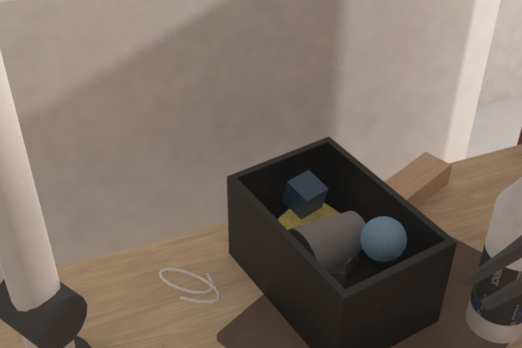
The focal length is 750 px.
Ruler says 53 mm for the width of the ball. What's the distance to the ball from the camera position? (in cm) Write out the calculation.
Actual span ~ 5.3 cm, as given
Edge pixels: (361, 239), (406, 239)
Span in the image = 406 - 361 = 45 px
Distance from the camera = focal length * actual span / span in the image = 750 * 5.3 / 45 = 88.3 cm
